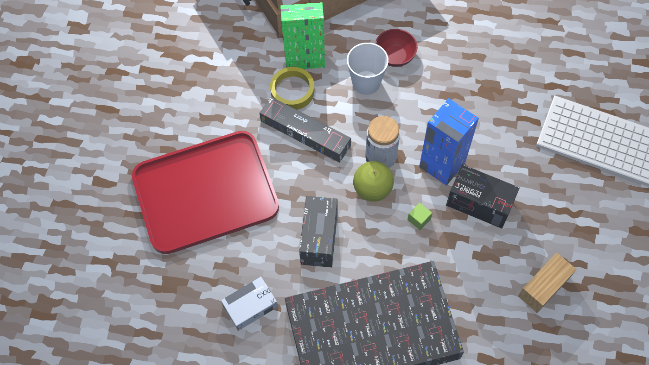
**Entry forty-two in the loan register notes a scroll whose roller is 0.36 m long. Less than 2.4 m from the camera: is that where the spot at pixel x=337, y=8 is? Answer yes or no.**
yes

